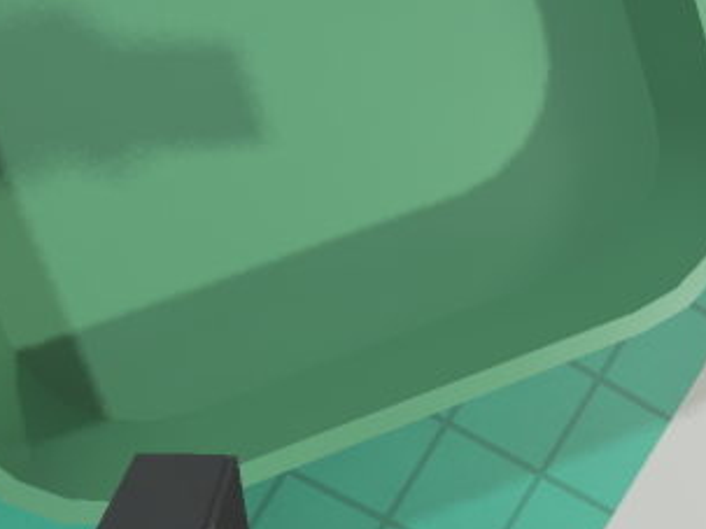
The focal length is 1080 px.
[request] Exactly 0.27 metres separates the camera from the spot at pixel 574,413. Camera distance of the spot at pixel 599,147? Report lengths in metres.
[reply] about 0.253 metres
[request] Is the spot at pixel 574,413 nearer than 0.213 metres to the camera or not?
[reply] nope
